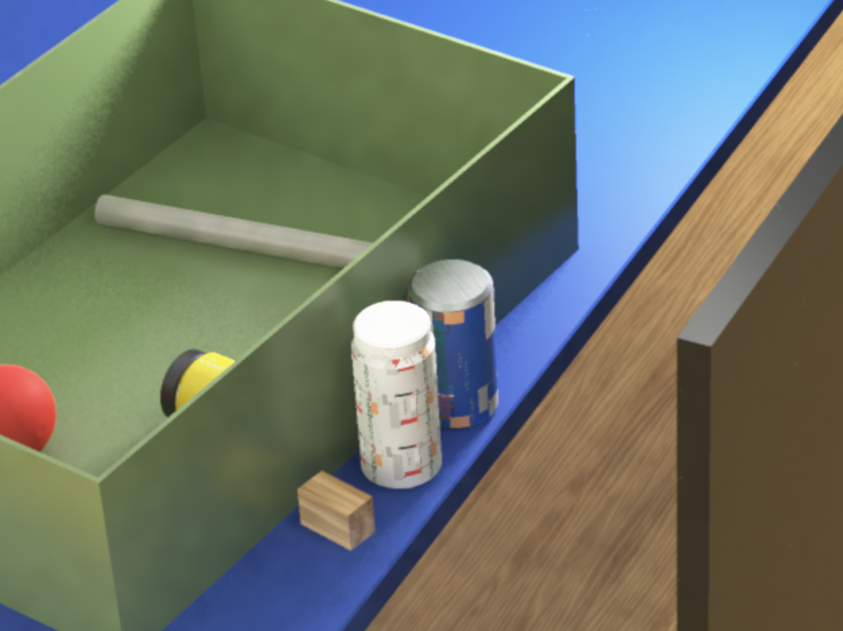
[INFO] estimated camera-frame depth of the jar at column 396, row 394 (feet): 7.7
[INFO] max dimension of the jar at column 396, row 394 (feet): 0.5
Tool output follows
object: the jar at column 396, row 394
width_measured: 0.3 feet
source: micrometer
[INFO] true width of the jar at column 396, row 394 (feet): 0.3
